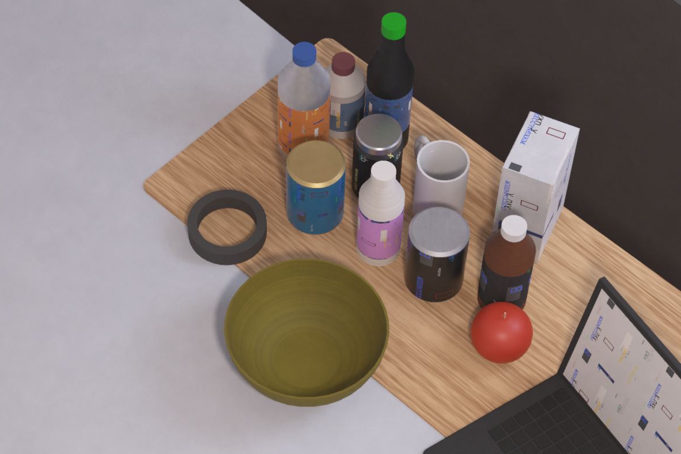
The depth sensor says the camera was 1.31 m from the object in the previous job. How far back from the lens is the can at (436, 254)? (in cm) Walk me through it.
Real size ~ 7.2 cm
Edge pixels: (406, 251), (466, 257)
Size in the image = sqrt((466 - 406)**2 + (257 - 251)**2) = 60 px
Focal length ~ 1810 px
Distance from the camera = focal length * real size / size in the image = 1810 * 7.2 / 60 = 217.2 cm
